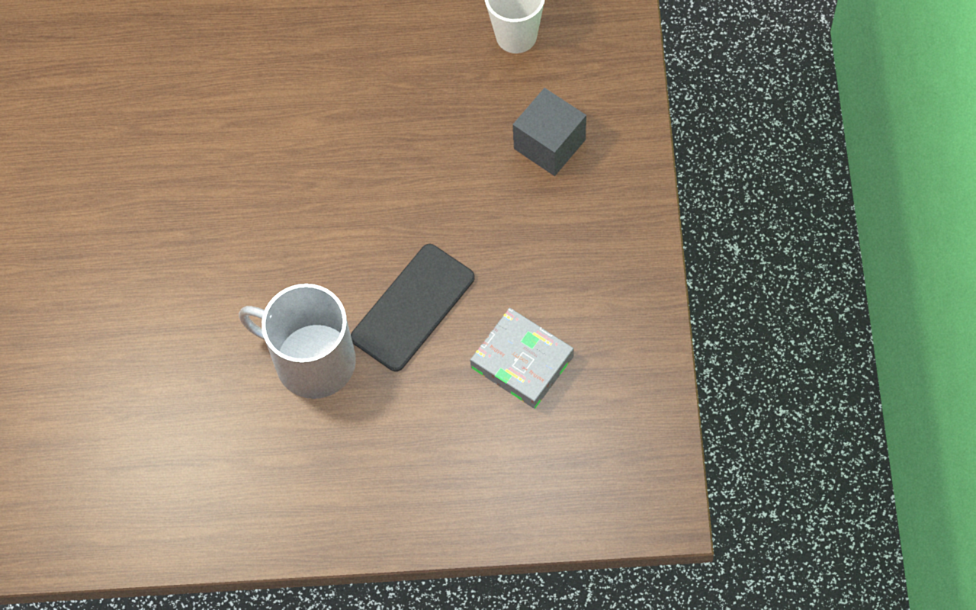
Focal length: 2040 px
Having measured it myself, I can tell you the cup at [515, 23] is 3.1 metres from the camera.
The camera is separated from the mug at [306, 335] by 3.02 metres.
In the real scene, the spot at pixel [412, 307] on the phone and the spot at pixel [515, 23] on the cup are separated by 0.47 metres, point to point.
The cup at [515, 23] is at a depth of 3.1 metres.
